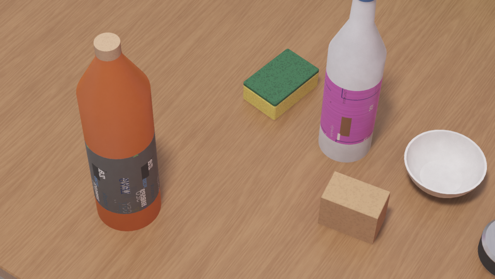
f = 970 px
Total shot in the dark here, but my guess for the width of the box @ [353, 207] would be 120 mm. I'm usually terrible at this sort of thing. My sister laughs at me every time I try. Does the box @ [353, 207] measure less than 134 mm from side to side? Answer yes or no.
Yes.
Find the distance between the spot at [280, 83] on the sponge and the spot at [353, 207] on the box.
256 mm.
